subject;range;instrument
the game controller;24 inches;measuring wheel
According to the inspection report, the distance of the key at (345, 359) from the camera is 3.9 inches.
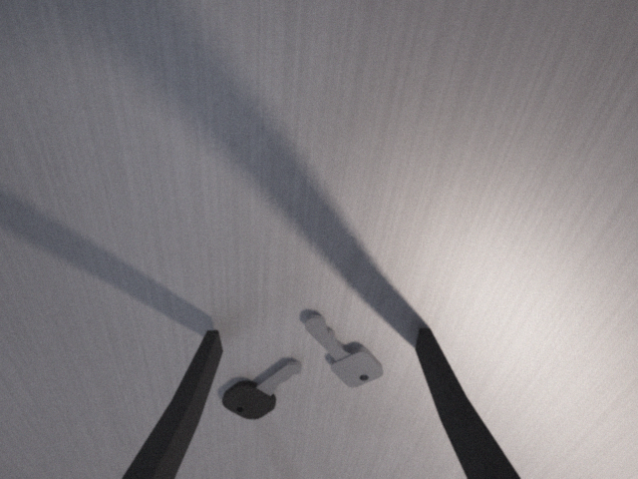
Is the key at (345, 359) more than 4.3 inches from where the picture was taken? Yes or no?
No
